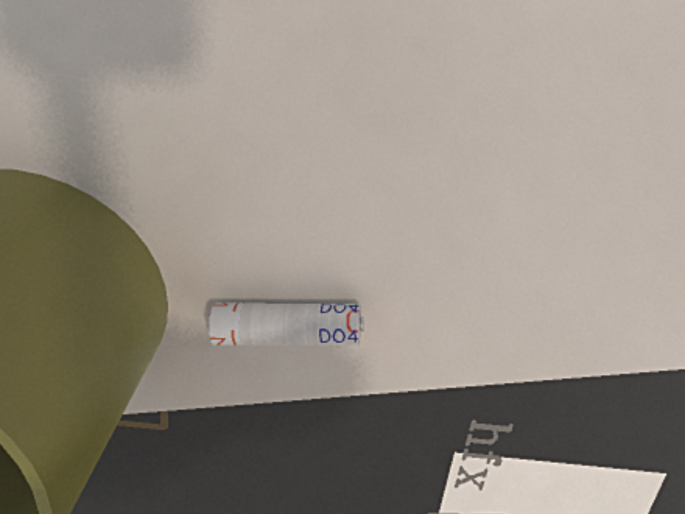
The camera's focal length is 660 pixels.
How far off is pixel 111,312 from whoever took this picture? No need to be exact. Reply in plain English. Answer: Around 8 in.
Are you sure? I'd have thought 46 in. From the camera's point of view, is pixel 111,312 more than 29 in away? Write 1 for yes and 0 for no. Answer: 0
